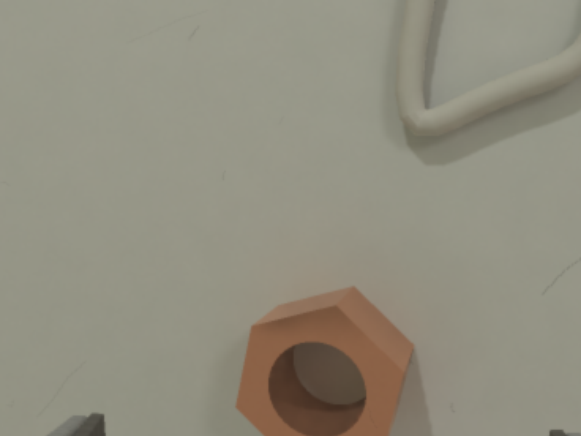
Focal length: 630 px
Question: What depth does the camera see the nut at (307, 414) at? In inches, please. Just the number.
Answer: 6.4

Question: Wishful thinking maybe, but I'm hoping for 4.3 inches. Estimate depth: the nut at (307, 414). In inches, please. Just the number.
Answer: 6.4

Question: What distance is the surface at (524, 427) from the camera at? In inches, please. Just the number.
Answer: 6.2

